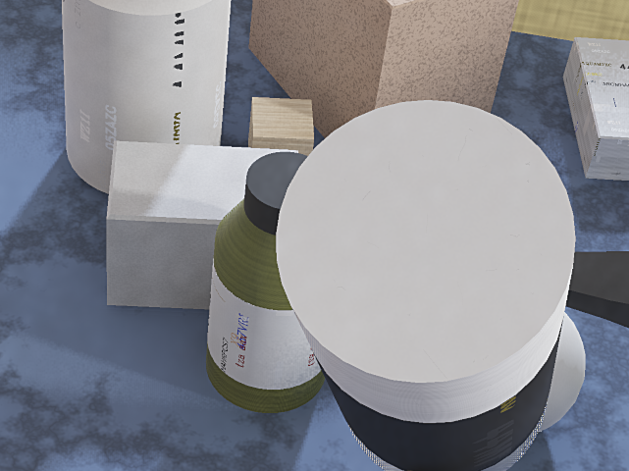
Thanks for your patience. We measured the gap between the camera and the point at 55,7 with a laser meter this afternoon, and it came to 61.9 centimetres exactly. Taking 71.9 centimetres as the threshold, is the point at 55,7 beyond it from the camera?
No
